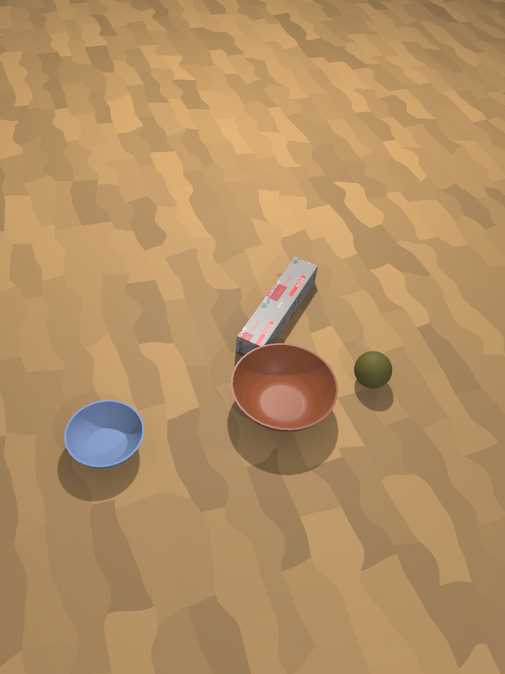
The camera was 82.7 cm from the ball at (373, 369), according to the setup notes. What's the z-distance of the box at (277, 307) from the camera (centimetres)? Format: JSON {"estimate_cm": 90.5}
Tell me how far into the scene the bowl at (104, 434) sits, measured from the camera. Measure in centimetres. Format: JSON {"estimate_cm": 78.2}
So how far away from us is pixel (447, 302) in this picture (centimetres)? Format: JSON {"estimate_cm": 99}
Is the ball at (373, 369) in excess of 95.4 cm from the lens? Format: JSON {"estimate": false}
